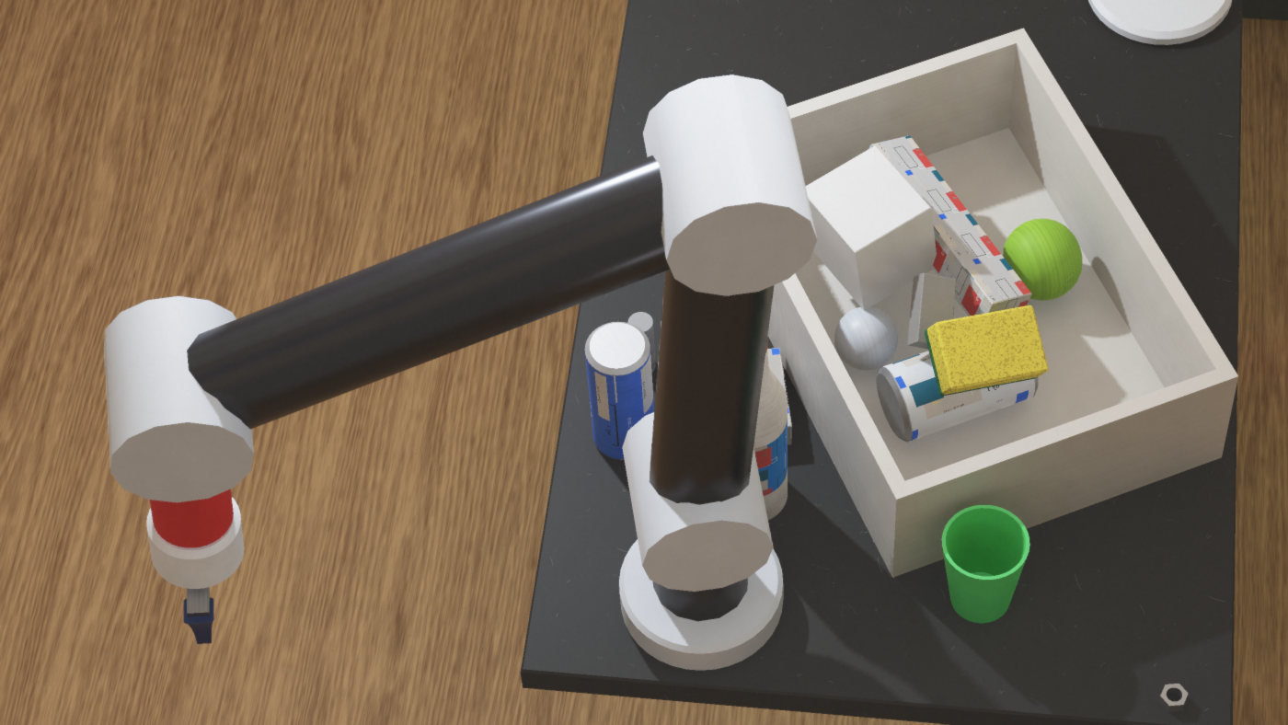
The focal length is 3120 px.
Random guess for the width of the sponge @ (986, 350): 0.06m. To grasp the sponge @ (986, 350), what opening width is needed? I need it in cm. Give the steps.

Distance ≈ 255.4 cm
Edges: (979, 315), (993, 385)
Size in the image = √((993 - 979)² + (385 - 315)²) = 71 px
Real size = distance · size in the image / focal length = 255.4 · 71 / 3120 = 5.8 cm
